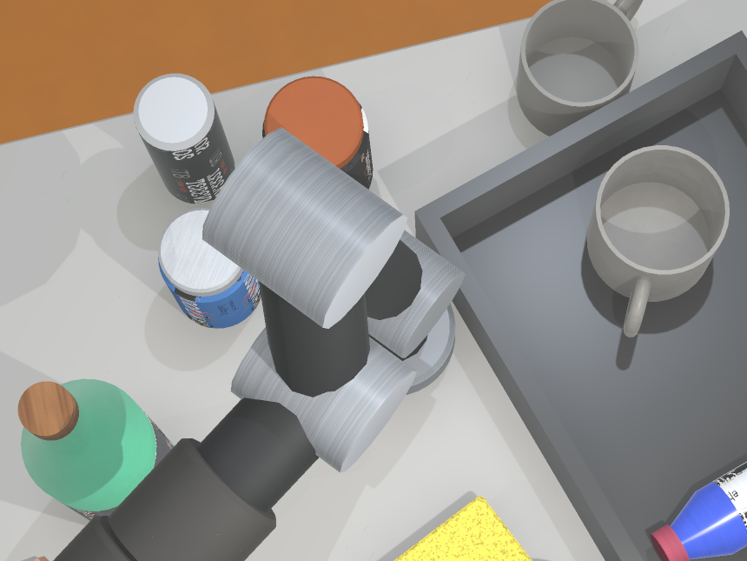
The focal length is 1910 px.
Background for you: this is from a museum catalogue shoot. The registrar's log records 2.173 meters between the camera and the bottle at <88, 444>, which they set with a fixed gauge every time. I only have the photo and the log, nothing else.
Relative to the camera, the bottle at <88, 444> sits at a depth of 2.173 meters.
